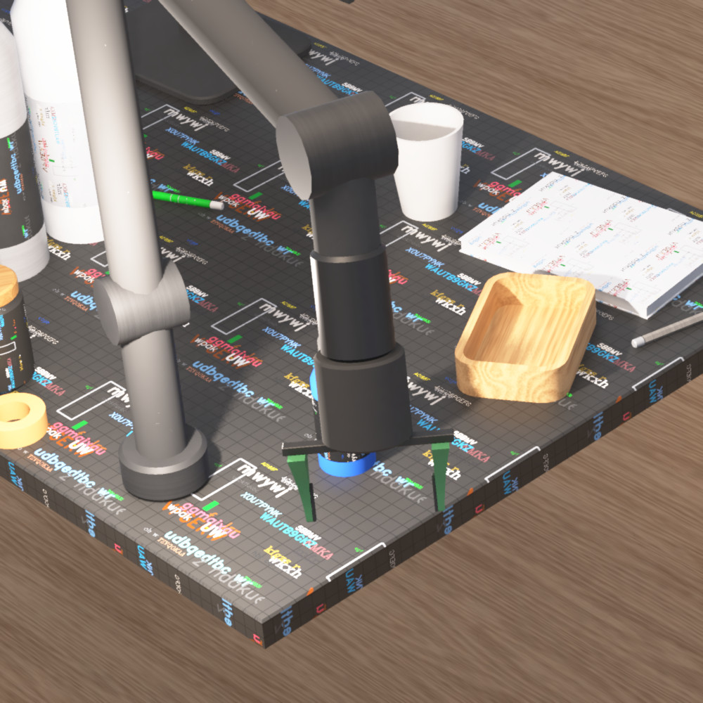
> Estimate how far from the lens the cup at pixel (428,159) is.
2.88 m
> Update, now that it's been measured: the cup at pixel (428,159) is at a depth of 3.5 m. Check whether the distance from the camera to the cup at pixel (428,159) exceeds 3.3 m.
Yep
